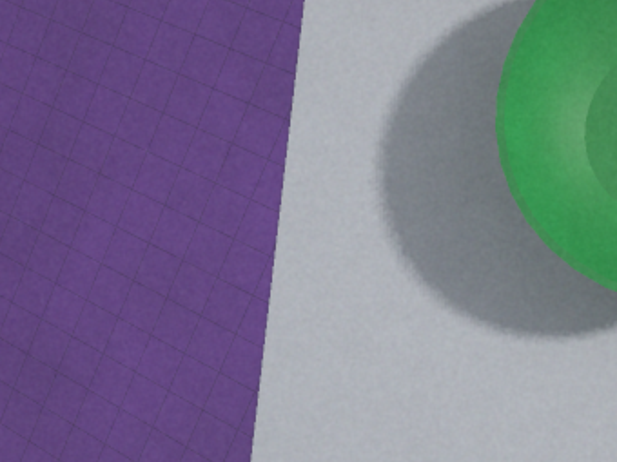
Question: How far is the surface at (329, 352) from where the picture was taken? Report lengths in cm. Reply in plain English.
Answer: The surface at (329, 352) sits 32 cm from the camera.

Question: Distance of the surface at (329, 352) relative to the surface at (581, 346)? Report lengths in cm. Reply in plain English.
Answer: The segment joining the surface at (581, 346) and the surface at (329, 352) has a length of 10.3 cm.

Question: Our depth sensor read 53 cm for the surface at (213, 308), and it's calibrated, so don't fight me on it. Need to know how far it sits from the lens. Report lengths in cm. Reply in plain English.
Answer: The surface at (213, 308) sits 53 cm from the camera.

